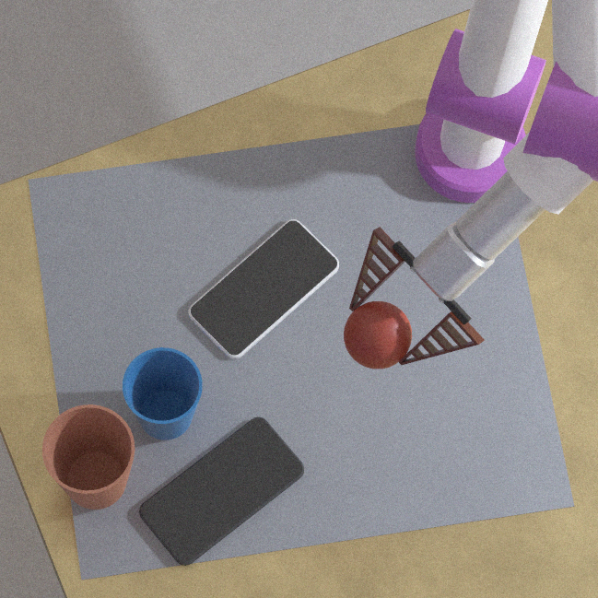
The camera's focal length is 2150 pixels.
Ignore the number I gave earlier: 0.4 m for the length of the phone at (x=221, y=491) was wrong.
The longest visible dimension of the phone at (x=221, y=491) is 0.15 m.
